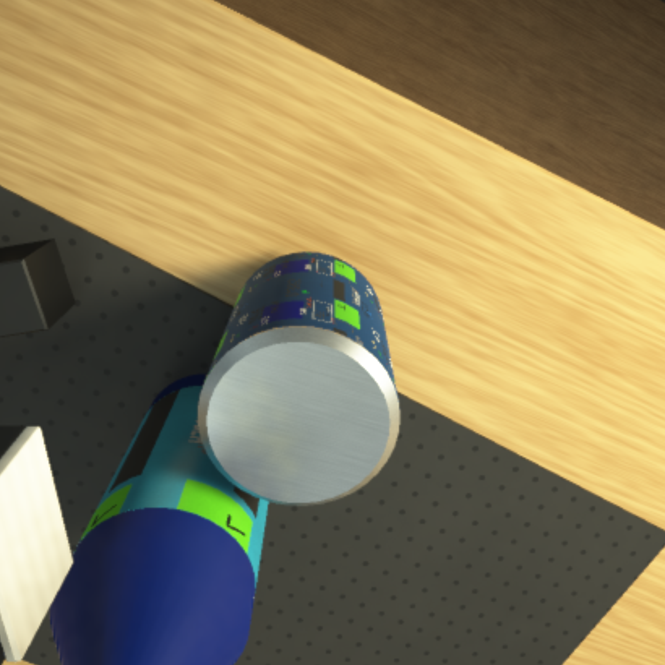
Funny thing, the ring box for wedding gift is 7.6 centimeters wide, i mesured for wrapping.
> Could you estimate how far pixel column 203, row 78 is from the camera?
32.3 centimeters
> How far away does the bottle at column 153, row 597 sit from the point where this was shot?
23.4 centimeters
